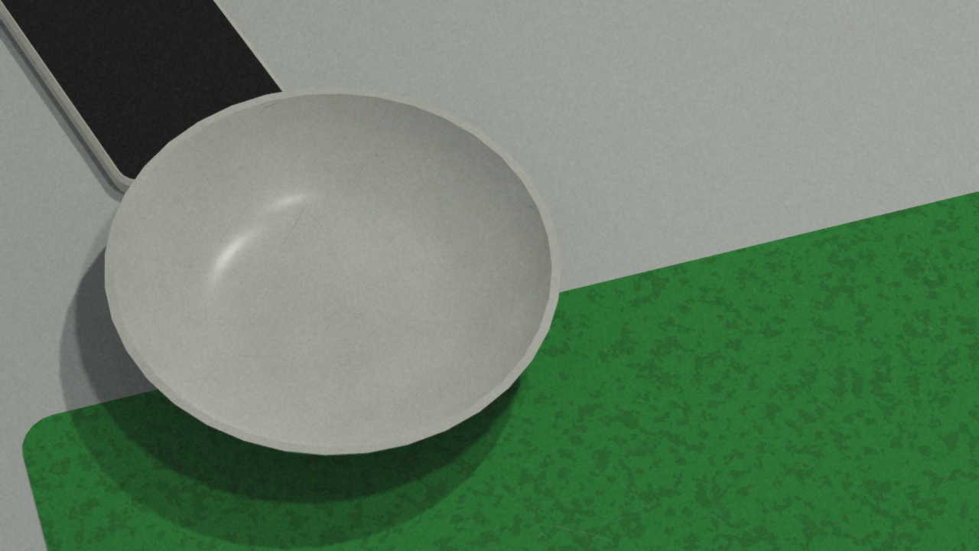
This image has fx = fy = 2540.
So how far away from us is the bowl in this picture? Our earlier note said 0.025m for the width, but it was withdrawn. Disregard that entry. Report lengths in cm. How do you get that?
True size ≈ 14.7 cm
Edge pixels: (106, 249), (558, 293)
Apparent size = √((558 - 106)² + (293 - 249)²) = 454 px
Depth = focal length · true size / apparent size = 2540 · 14.7 / 454 = 82.2 cm
